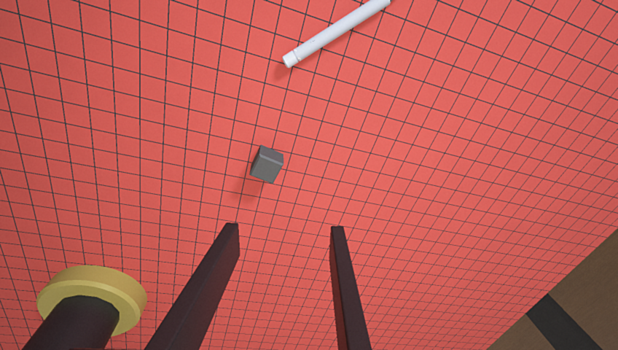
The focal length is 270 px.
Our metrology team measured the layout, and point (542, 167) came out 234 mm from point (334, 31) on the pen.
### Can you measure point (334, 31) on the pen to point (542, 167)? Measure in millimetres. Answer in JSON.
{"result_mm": 234}

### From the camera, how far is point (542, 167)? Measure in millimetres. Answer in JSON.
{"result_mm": 253}

